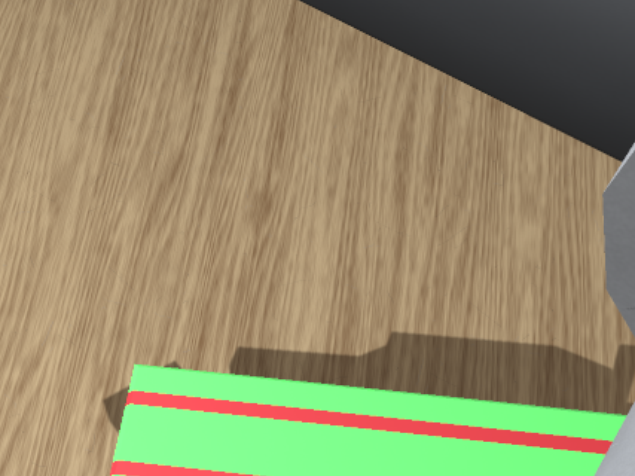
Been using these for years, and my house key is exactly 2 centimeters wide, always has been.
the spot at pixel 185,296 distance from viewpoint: 134.1 centimeters.
